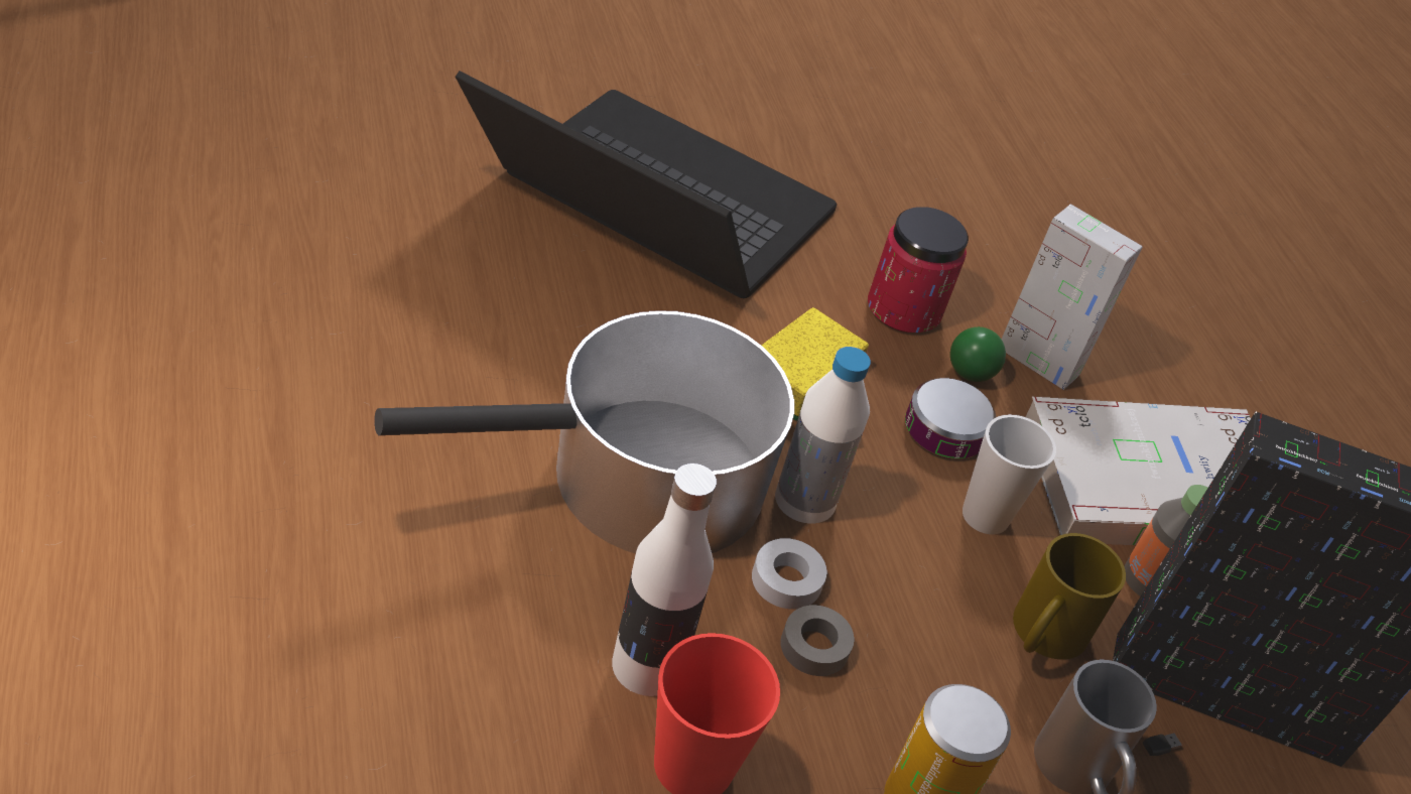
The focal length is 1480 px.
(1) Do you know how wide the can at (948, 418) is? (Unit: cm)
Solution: I'd put it at 7.7 centimeters.
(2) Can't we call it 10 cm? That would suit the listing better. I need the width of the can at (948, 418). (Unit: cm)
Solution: Approximately 7.7 centimeters.
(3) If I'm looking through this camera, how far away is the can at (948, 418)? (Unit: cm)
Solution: Estimated at 144.1 centimeters.
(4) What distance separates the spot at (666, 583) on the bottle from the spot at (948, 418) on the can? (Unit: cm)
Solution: I'd say 44.8 centimeters.
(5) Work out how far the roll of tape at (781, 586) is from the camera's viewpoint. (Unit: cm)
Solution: It's about 127.7 centimeters away.
